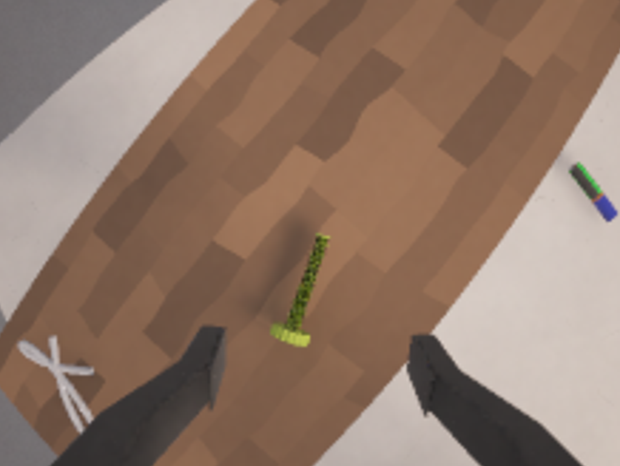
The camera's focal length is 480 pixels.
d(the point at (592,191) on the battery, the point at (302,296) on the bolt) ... 19.7 centimetres
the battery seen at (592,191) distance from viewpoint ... 27.4 centimetres
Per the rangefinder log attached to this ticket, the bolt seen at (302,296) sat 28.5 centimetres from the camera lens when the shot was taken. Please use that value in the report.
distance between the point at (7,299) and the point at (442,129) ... 34.9 centimetres
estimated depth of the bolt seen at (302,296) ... 28.5 centimetres
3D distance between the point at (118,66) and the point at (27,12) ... 118.9 centimetres
